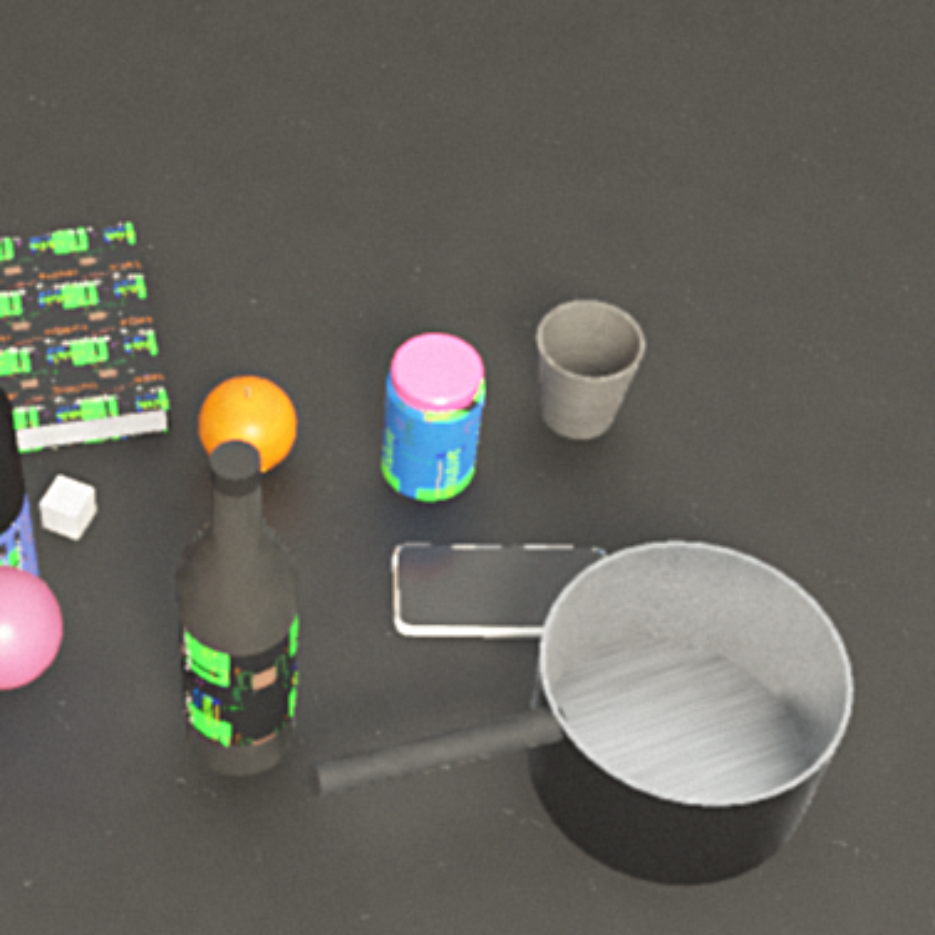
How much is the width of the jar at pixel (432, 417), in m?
0.07 m.

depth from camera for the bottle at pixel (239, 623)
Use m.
1.27 m.

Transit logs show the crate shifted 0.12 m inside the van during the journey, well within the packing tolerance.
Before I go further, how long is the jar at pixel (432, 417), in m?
0.13 m.

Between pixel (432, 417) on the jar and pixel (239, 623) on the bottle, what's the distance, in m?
0.28 m.

